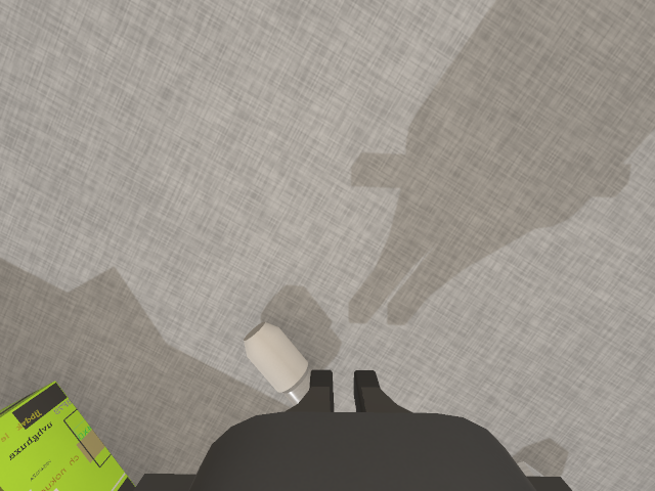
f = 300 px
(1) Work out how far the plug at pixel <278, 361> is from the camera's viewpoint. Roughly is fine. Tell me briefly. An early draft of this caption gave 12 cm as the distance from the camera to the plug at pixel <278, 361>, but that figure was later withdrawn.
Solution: 14 cm or so.
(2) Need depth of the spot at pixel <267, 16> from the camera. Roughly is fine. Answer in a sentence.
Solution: The spot at pixel <267, 16> sits about 13 cm away.
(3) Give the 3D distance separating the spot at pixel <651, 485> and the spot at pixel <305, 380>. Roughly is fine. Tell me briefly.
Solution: Roughly 21 cm in a straight line.
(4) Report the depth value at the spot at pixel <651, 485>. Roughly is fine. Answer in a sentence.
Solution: It's about 17 cm away.
